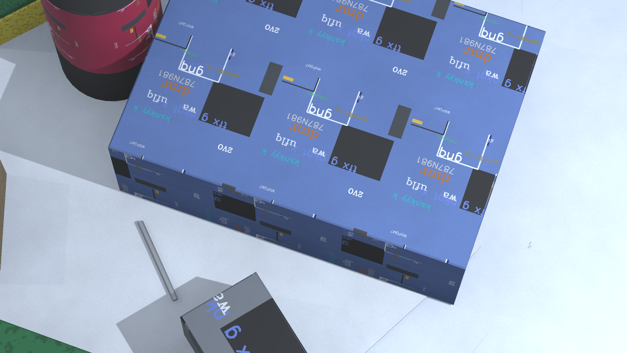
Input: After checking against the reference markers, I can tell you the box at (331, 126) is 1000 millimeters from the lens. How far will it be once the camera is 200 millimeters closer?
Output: 800 millimeters
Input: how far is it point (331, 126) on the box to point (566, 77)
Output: ~173 millimeters
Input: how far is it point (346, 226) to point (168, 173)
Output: ~103 millimeters
